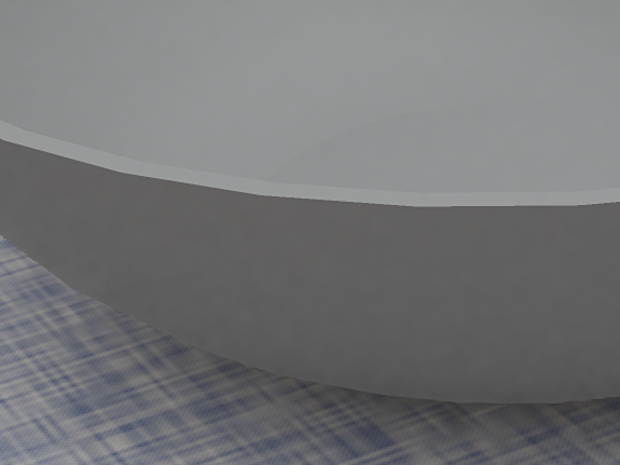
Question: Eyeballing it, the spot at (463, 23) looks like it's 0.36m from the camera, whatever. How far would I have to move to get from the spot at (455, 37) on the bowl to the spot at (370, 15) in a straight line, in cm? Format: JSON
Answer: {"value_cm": 1.4}

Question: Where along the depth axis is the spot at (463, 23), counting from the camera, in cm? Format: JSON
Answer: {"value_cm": 39.6}

